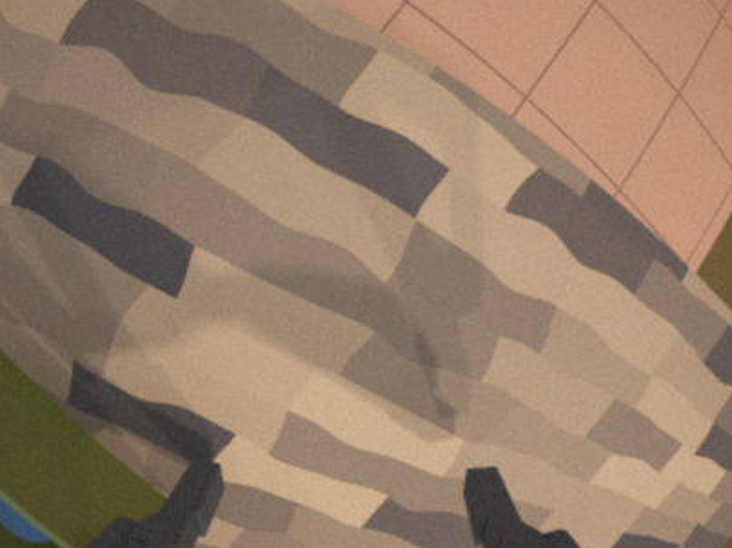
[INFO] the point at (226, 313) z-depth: 16 cm.
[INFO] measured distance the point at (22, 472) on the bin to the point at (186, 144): 12 cm.
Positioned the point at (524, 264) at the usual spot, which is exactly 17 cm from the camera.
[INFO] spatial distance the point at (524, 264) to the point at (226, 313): 11 cm.
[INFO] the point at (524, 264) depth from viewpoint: 17 cm.
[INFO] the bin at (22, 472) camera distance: 12 cm.
